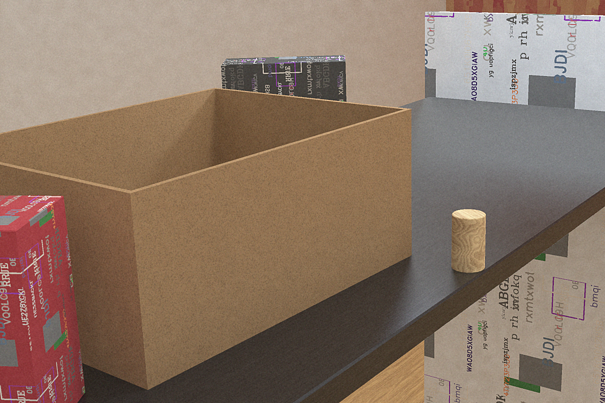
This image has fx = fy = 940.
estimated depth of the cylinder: 100.1 cm.
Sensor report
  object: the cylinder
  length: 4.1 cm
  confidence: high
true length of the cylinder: 4.1 cm.
